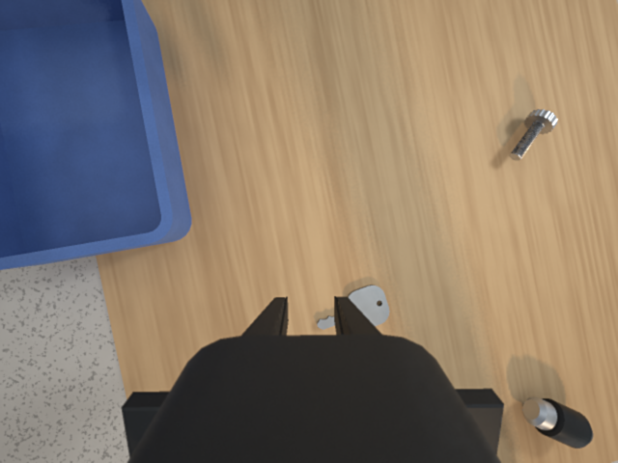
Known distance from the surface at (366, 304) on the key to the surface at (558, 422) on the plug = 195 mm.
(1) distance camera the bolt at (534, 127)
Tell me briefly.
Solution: 289 mm from the camera.
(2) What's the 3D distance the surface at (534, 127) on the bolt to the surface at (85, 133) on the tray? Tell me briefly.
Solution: Straight line: 381 mm.
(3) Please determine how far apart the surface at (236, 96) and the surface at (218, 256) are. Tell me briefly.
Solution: 135 mm
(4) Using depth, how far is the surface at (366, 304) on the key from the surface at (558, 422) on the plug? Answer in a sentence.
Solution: I get 195 mm.
